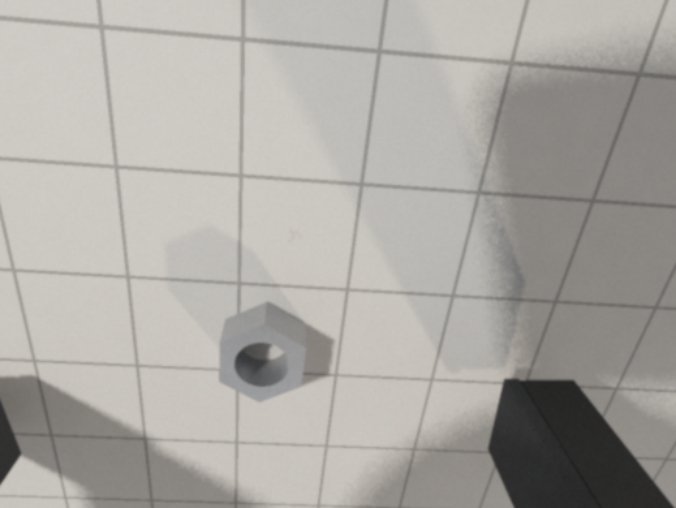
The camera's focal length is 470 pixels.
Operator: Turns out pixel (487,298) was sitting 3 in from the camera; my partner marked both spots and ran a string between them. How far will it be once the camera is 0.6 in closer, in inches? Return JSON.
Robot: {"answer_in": 2.4}
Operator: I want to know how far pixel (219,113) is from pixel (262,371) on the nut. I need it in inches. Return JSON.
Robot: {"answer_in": 1.6}
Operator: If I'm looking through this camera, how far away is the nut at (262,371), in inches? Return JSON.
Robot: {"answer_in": 2.9}
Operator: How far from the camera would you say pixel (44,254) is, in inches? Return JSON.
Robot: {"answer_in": 2.6}
